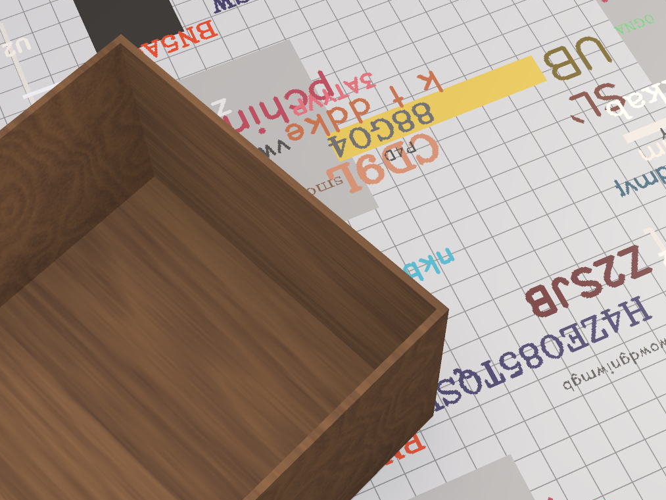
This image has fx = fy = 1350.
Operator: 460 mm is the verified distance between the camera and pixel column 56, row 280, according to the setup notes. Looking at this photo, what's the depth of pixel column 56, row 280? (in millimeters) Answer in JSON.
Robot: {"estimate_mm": 460}
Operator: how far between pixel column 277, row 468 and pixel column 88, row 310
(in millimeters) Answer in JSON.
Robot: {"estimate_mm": 133}
